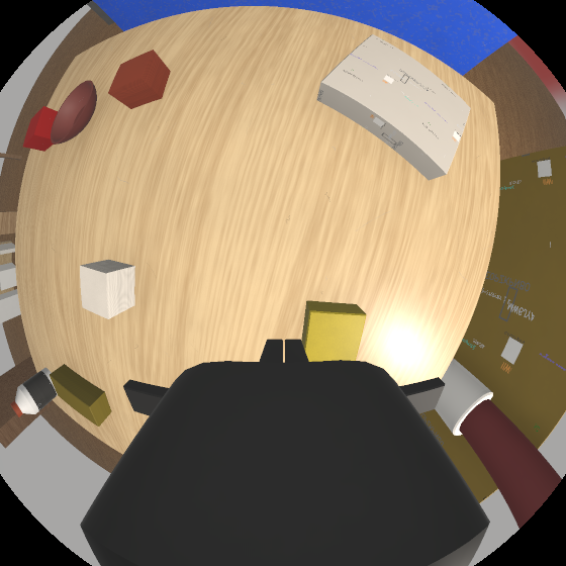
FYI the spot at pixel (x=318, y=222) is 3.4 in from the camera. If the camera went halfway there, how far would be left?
Going by the figure you gave, it's 1.7 in.

